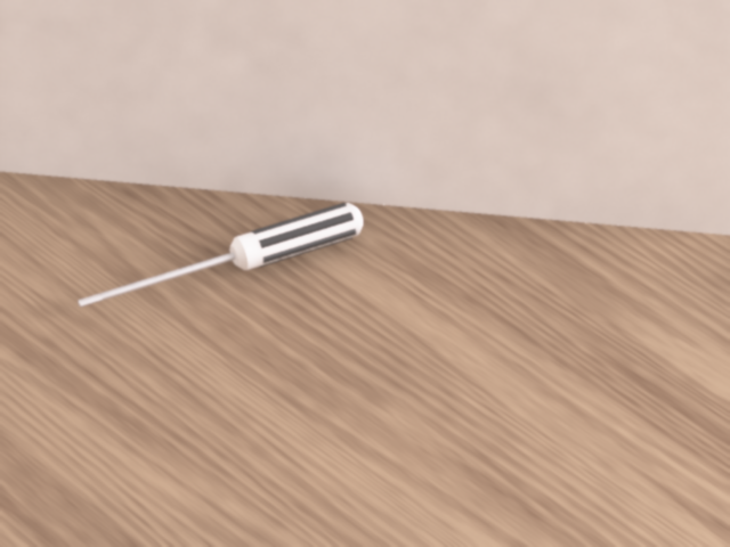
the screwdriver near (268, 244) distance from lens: 127.6 cm
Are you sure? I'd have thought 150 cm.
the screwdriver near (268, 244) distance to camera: 127.6 cm
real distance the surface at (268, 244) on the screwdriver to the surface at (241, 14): 9.8 cm
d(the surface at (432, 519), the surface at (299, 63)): 22 cm
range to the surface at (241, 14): 126.4 cm
